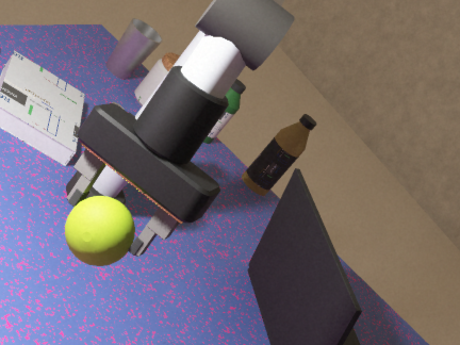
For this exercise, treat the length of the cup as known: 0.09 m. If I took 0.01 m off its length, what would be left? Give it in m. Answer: 0.08
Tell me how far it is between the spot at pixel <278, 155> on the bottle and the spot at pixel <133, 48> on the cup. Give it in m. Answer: 0.26
